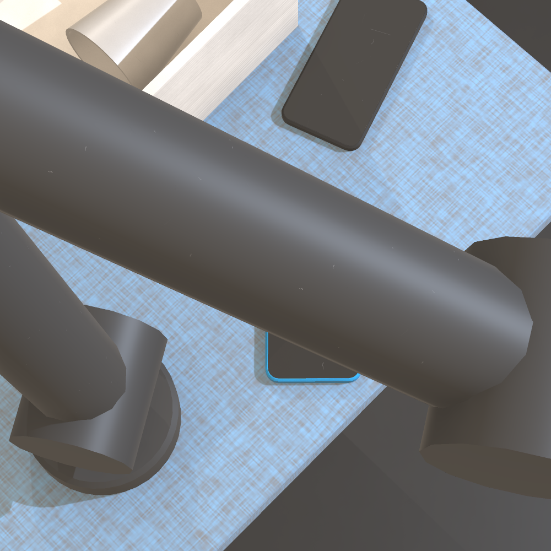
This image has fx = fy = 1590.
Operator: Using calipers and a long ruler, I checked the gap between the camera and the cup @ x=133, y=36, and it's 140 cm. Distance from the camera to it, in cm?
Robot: 140 centimetres
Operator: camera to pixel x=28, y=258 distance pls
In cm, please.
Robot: About 99.3 centimetres
